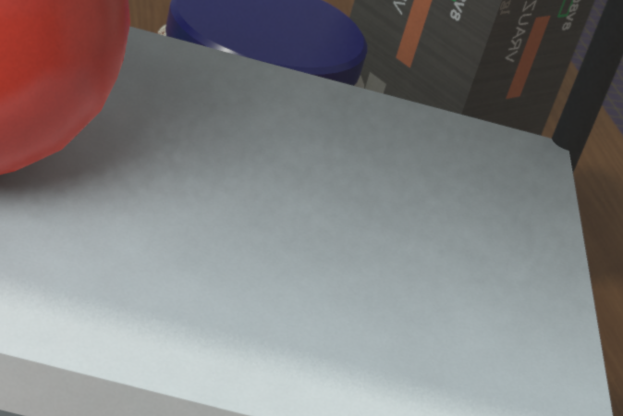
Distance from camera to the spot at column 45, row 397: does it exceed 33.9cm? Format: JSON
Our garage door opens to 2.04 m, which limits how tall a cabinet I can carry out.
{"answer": false}
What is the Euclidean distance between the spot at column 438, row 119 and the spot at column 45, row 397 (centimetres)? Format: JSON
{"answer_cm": 18.3}
